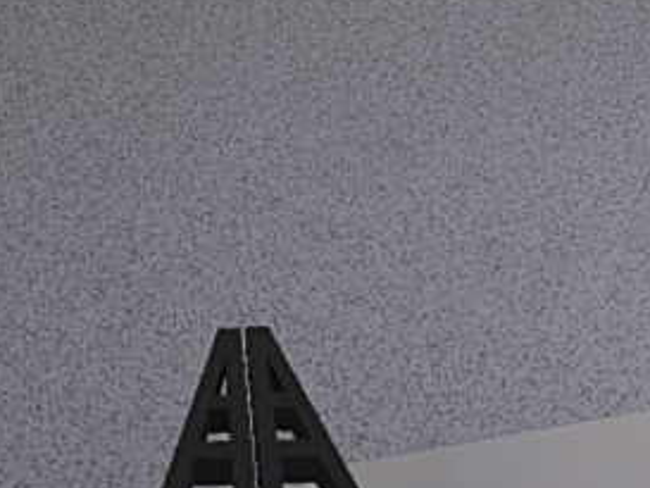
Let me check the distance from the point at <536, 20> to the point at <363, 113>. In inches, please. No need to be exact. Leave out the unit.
6
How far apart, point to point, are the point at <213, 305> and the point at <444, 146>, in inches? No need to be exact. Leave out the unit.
6
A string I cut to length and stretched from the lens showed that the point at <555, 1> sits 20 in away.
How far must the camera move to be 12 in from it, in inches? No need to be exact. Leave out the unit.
8
